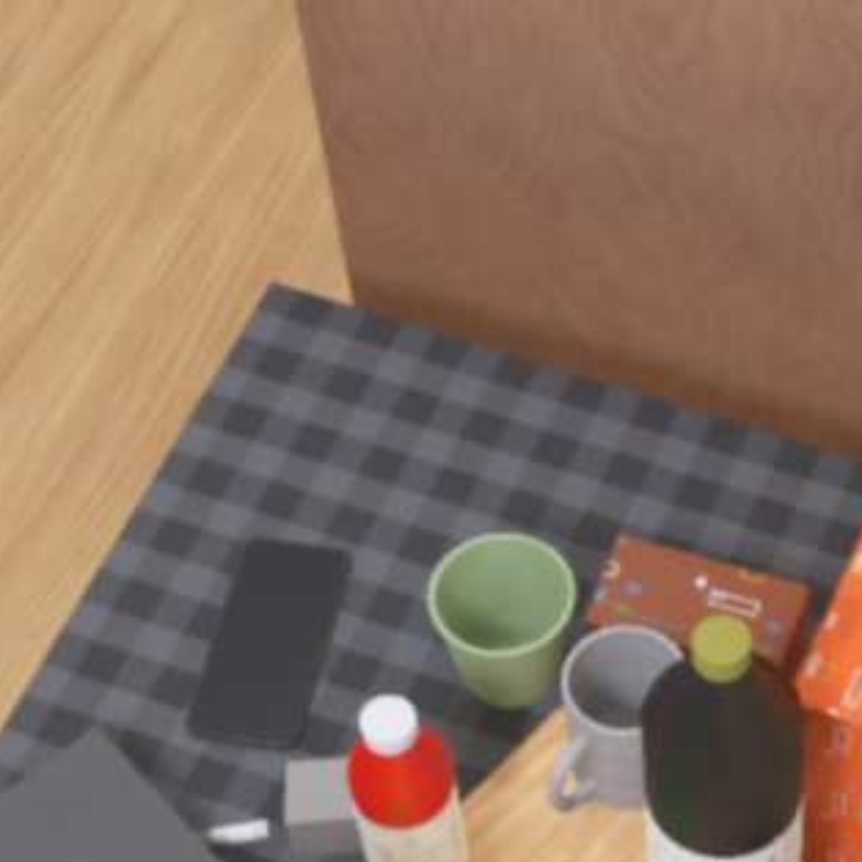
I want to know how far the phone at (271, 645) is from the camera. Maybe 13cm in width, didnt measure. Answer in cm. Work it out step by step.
Real size ≈ 7.3 cm
Edge pixels: (219, 627), (324, 660)
Size in pixels = sqrt((324 - 219)^2 + (660 - 627)^2) = 110 px
Focal length ≈ 2710 px
Distance from the camera = focal length * real size / size in pixels = 2710 * 7.3 / 110 = 179.8 cm
